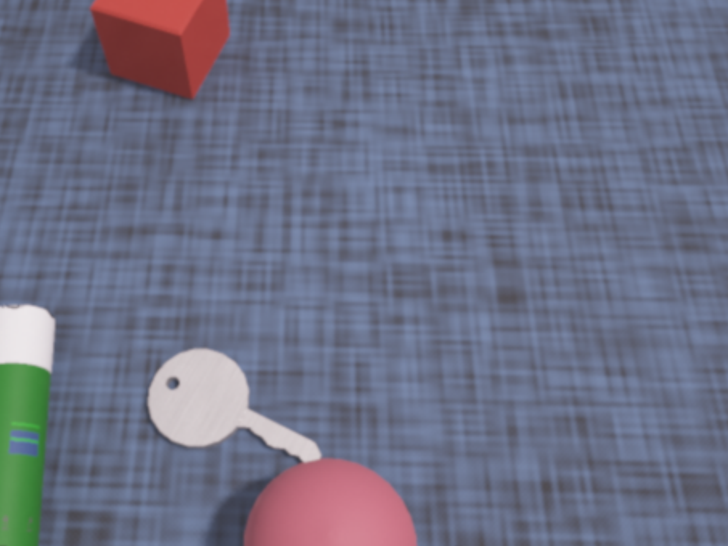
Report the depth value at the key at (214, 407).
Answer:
Somewhere near 20.3 cm.
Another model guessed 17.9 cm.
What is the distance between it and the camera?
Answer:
About 20.3 cm.
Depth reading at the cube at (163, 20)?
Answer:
Estimated at 22.7 cm.
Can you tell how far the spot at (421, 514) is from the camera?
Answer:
That's 19.9 cm.
